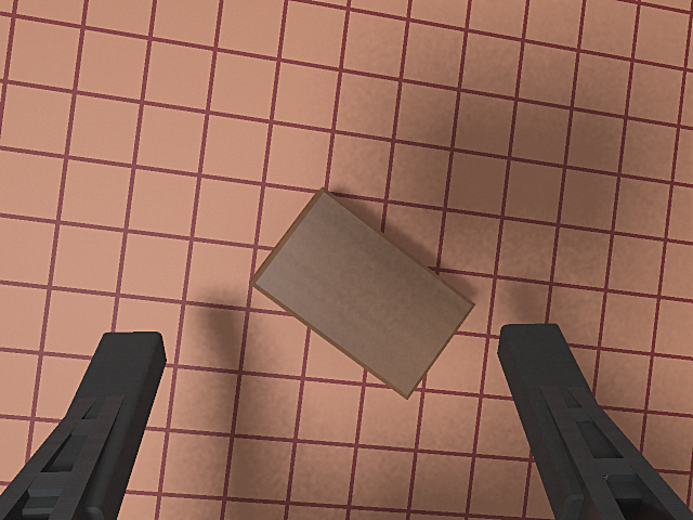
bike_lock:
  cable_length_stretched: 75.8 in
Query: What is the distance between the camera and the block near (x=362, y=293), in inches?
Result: 6.3
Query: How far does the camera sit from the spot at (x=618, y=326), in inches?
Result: 7.6
